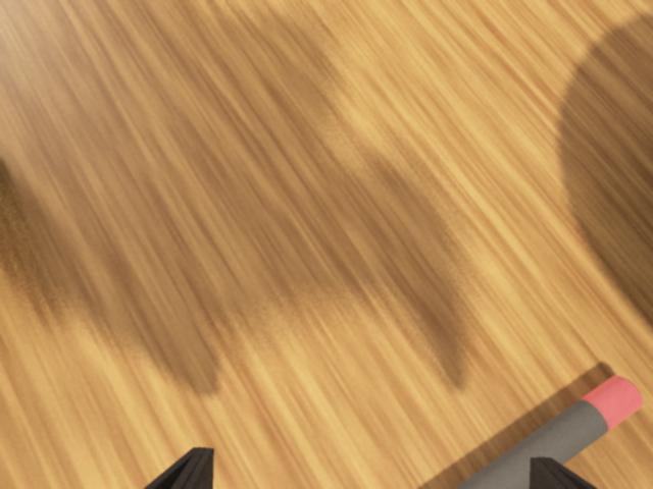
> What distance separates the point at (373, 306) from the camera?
16.8 centimeters.
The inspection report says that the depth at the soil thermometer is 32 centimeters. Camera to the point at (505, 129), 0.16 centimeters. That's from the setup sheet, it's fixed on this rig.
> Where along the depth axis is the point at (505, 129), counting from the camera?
I think there's been a mix-up: it looks like 19.5 centimeters, not 0.16 centimeters.
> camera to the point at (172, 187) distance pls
17.6 centimeters.
